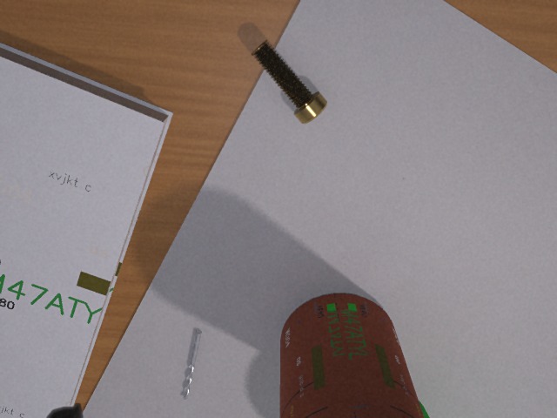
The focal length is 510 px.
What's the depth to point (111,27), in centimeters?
23.1cm
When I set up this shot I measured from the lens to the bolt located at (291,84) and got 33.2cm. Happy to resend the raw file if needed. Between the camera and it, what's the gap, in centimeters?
33.2cm
